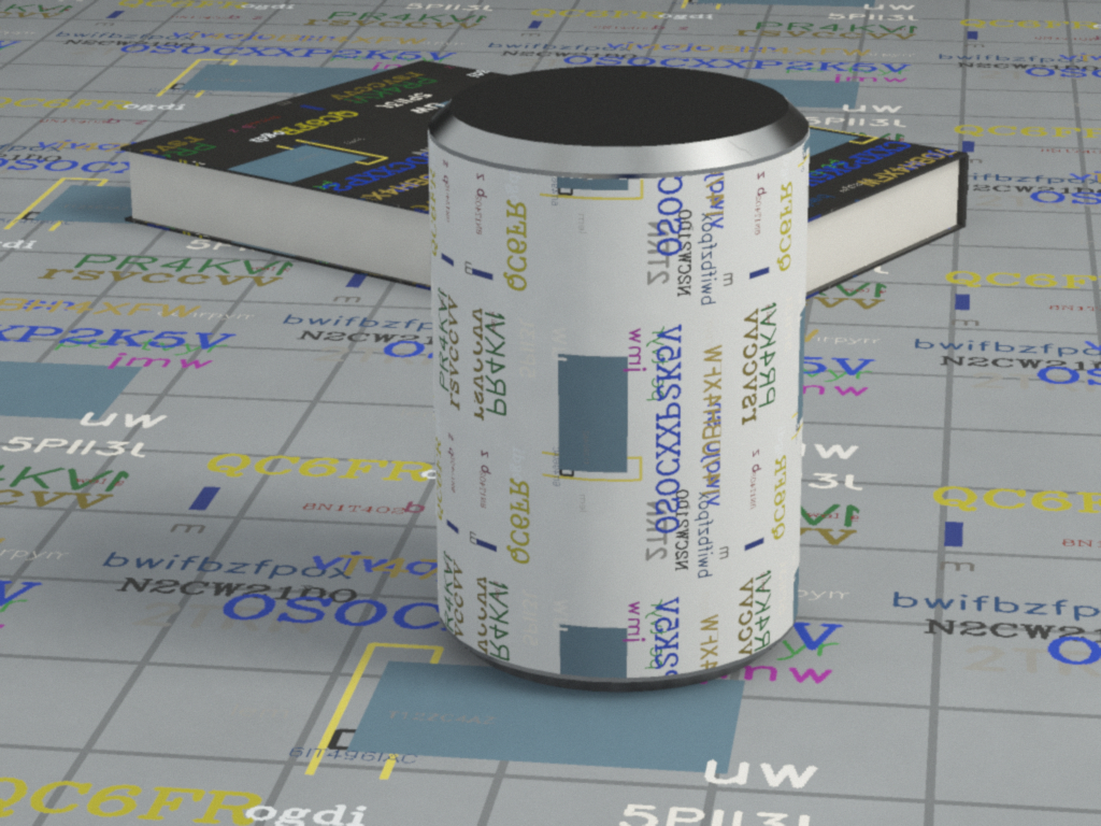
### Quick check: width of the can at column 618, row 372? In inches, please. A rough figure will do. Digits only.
3

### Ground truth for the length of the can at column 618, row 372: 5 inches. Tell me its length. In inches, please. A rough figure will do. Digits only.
5

